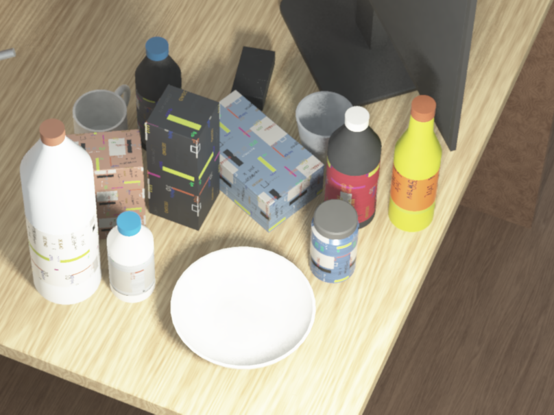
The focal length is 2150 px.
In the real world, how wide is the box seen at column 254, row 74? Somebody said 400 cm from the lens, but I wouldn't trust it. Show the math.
Distance from the camera ~ 294.3 cm
Opposite edges: (236, 72), (269, 81)
Size in pixels = sqrt((269 - 236)**2 + (81 - 72)**2) = 34 px
Real size = distance from the camera * size in pixels / focal length = 294.3 * 34 / 2150 = 4.7 cm
